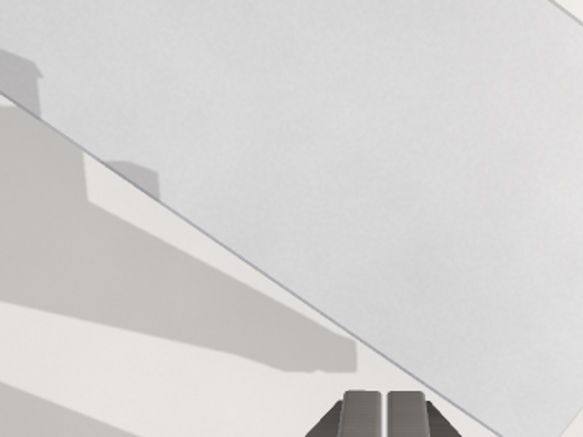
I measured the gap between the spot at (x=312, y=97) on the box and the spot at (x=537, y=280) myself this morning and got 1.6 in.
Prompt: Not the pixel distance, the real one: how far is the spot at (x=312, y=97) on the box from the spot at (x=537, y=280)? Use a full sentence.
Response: Going straight from the spot at (x=312, y=97) on the box to the spot at (x=537, y=280) covers 1.6 in.

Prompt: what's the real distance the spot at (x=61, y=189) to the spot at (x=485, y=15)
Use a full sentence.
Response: The direct distance between the spot at (x=61, y=189) and the spot at (x=485, y=15) works out to 3 in.

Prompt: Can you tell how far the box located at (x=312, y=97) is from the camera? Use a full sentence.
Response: The camera depth at the box located at (x=312, y=97) is 4.2 in.

